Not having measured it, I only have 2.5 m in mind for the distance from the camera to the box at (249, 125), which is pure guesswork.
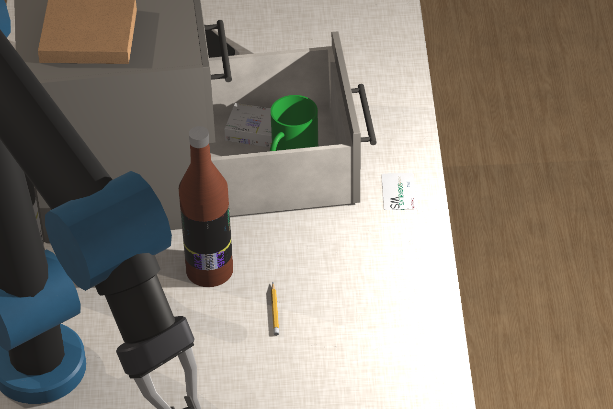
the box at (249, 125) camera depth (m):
3.22
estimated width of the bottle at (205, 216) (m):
0.07
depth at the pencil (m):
2.96
